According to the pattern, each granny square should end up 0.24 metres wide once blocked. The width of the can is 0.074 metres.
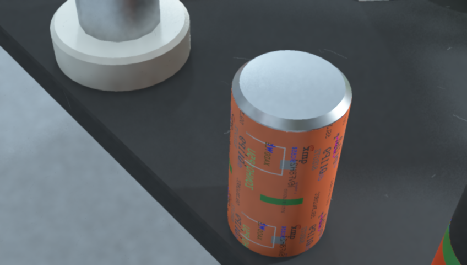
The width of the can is 0.074 metres.
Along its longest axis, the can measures 0.154 metres.
